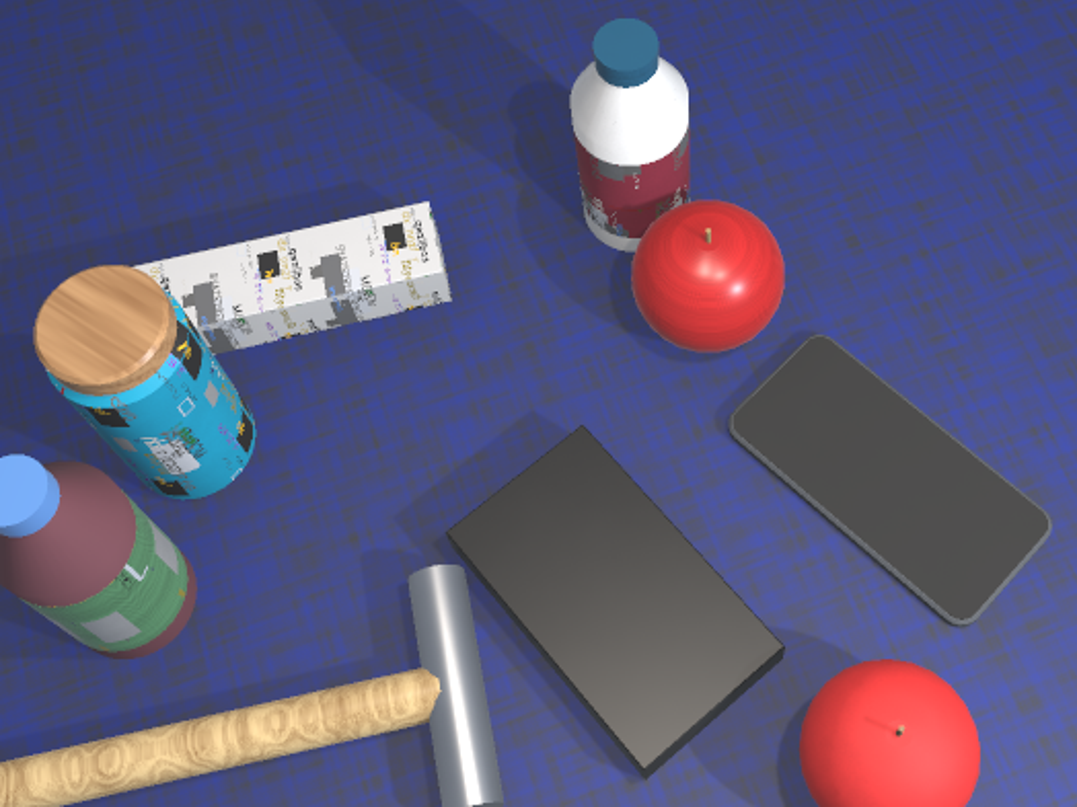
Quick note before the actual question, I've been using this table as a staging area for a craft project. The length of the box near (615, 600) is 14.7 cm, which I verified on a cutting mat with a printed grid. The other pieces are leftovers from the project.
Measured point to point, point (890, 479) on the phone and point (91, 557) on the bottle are 36.6 cm apart.
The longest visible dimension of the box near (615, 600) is 14.7 cm.
